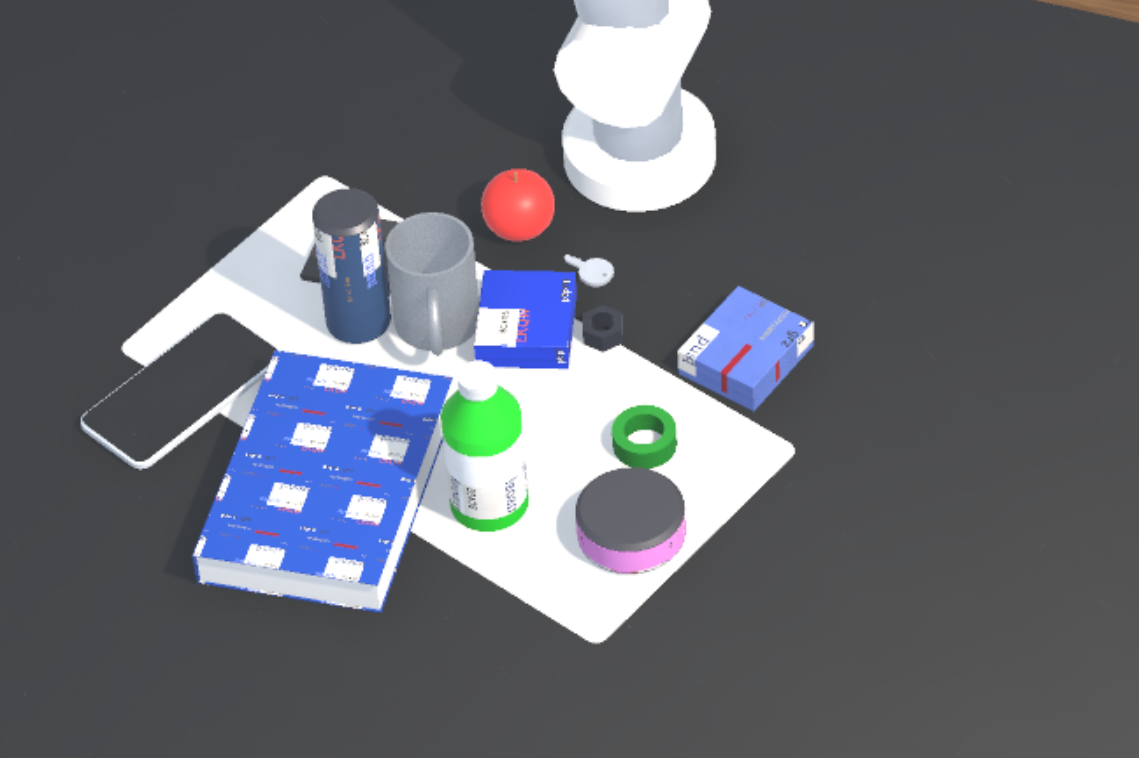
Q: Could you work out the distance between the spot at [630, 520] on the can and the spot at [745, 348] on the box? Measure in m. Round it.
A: 0.2
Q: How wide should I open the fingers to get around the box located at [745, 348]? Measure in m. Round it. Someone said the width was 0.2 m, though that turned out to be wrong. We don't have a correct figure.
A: 0.1
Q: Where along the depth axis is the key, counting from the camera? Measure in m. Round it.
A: 3.9
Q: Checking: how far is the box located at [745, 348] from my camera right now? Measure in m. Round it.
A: 3.8
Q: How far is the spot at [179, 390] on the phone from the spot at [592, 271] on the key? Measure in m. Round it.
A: 0.4
